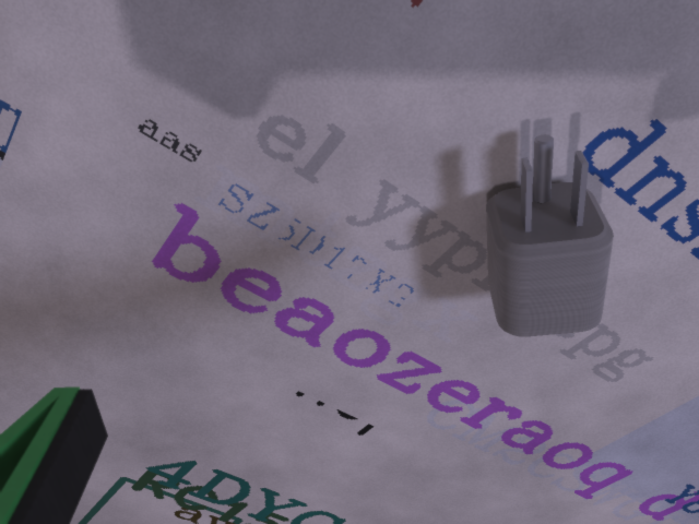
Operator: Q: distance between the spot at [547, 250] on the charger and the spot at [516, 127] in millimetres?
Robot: 36 mm.
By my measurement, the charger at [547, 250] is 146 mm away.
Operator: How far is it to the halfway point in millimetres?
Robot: 73 mm.
